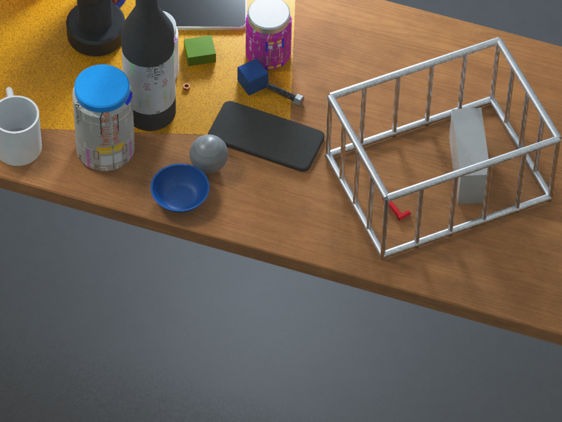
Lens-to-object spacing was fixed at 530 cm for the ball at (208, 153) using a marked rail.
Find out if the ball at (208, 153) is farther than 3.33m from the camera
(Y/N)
Y

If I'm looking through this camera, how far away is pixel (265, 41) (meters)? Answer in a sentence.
The depth is 5.42m.

